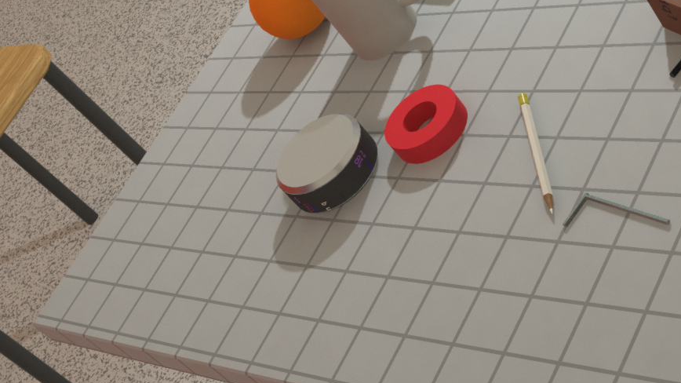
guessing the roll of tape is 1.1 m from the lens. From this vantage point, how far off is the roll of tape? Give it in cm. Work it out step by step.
True span ~ 6.6 cm
Edges: (394, 149), (458, 98)
Span in the image = sqrt((458 - 394)**2 + (149 - 98)**2) = 82 px
Focal length ~ 1280 px
Depth = focal length * true span / span in the image = 1280 * 6.6 / 82 = 103.0 cm
